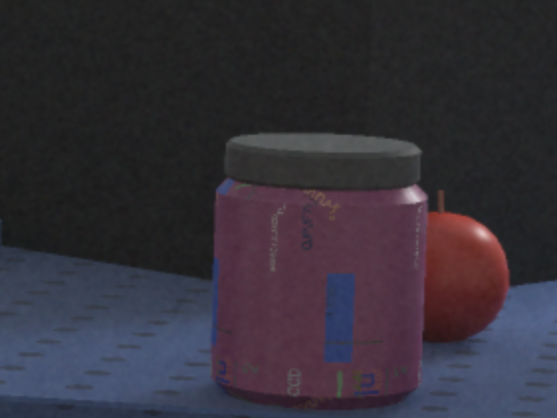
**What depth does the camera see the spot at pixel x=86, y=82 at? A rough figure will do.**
About 6 feet from the camera.

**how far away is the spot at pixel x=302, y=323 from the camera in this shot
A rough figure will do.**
4 feet, roughly.

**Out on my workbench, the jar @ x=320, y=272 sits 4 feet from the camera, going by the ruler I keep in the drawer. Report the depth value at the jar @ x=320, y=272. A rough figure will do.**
I'll go with the given 4 feet.

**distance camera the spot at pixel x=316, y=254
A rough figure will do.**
4 feet from the camera.

